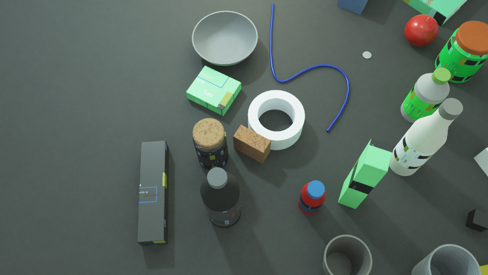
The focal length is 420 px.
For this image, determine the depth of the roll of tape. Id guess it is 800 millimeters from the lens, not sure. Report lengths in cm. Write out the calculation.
Physical size ≈ 12.0 cm
Endpoints: (256, 97), (298, 138)
Apparent size = sqrt((298 - 256)^2 + (138 - 97)^2) = 59 px
Depth = focal length * physical size / apparent size = 420 * 12.0 / 59 = 85.4 cm
